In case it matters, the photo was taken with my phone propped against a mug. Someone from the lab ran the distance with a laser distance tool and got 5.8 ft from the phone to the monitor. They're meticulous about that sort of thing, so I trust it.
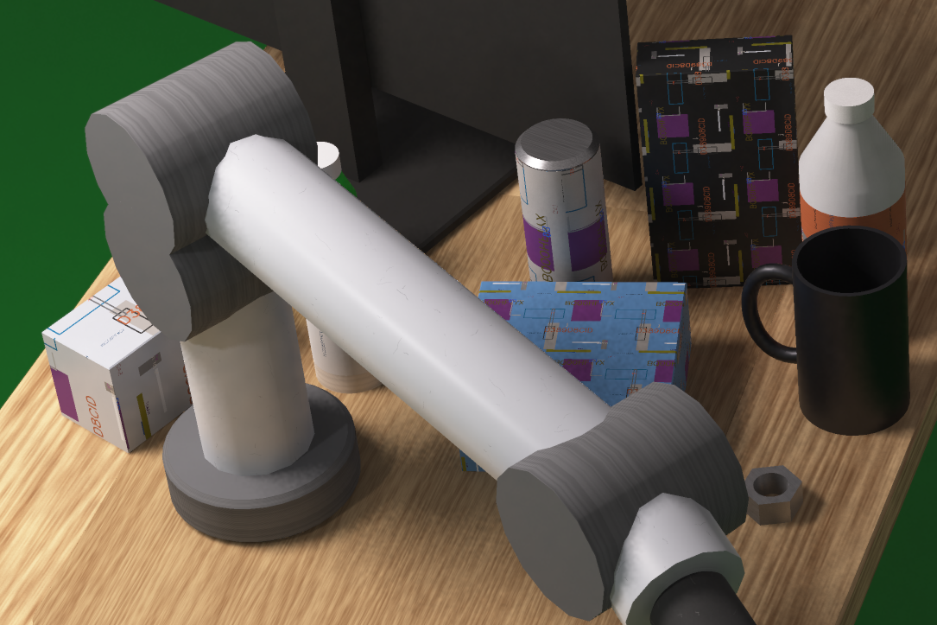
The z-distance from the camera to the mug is 5.2 ft.
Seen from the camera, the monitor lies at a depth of 5.8 ft.
